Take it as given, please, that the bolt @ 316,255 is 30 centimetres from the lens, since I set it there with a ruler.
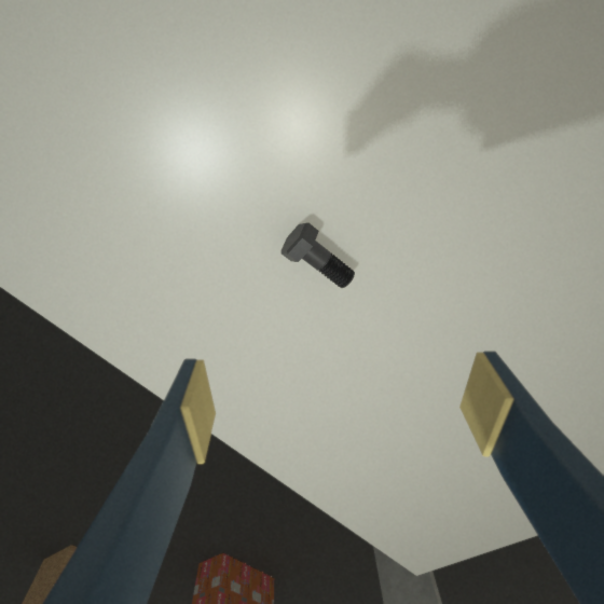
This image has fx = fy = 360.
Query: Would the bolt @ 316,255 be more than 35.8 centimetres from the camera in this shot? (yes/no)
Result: no
